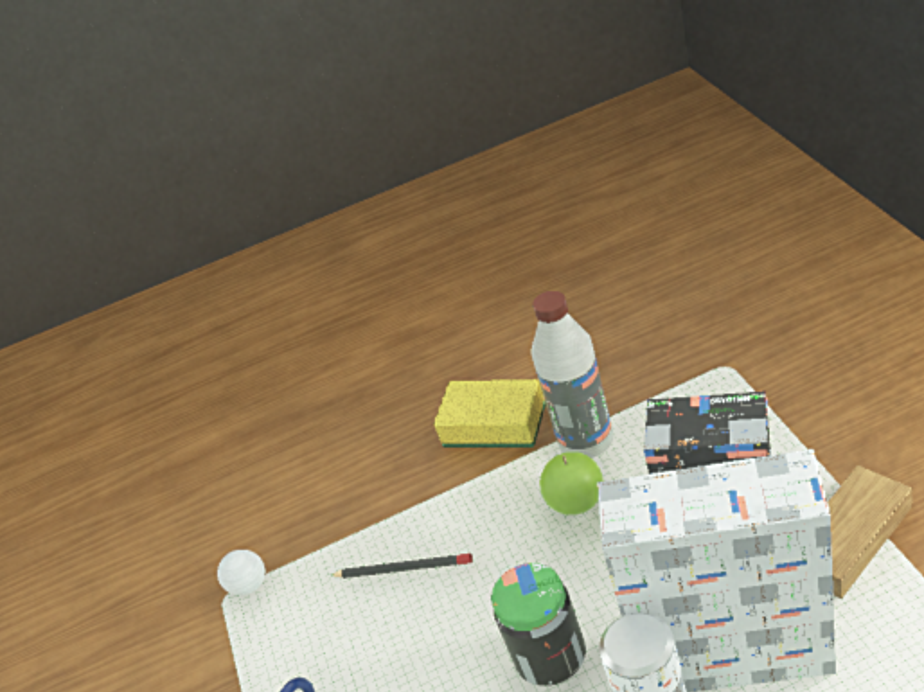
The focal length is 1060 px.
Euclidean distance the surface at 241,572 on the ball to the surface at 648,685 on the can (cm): 44.9
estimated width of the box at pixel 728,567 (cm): 15.4
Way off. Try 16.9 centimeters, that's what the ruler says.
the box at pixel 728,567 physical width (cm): 16.9
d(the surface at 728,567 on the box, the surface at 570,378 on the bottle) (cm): 33.4
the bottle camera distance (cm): 108.7
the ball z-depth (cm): 110.2
